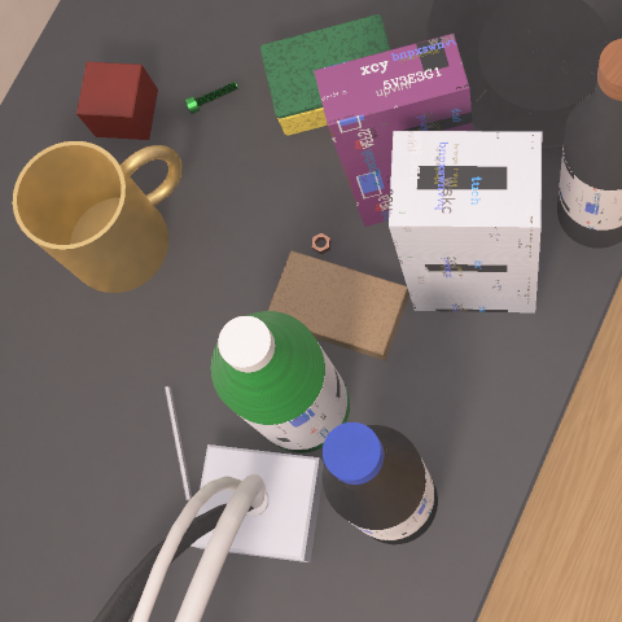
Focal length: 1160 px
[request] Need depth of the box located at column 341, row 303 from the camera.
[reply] The camera is 0.838 meters from the box located at column 341, row 303.
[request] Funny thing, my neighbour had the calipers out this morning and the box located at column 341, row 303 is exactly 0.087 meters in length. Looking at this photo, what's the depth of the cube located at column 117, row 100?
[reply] The camera is 0.812 meters from the cube located at column 117, row 100.
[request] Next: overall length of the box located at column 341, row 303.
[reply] It's 0.087 meters long.
